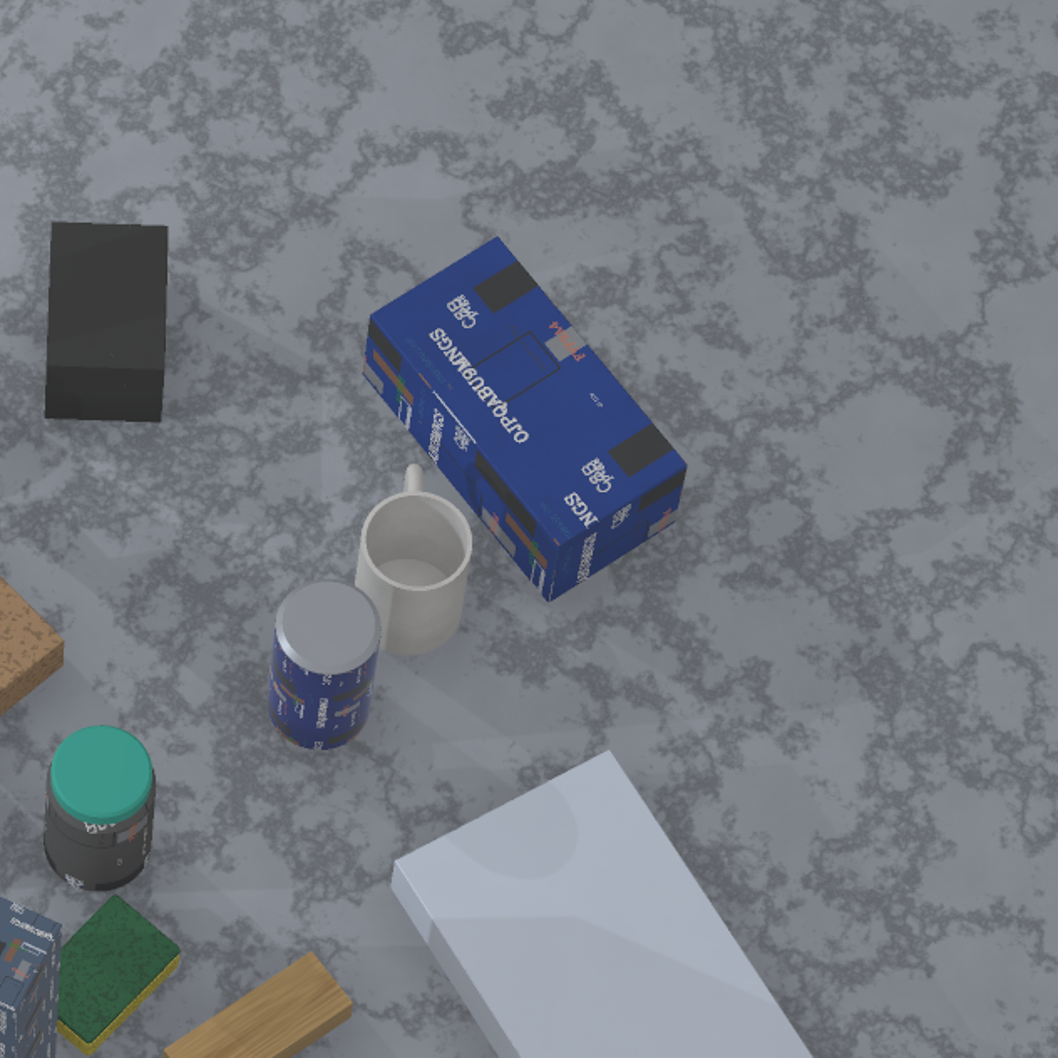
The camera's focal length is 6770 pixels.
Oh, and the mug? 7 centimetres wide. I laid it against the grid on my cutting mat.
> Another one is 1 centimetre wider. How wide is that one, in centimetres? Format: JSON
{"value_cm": 8}
